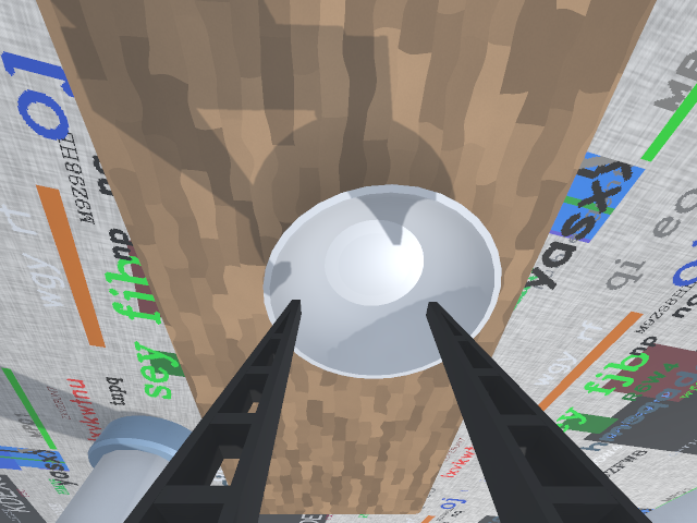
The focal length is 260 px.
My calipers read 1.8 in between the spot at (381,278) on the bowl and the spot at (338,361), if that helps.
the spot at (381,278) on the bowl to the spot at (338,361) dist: 1.8 in
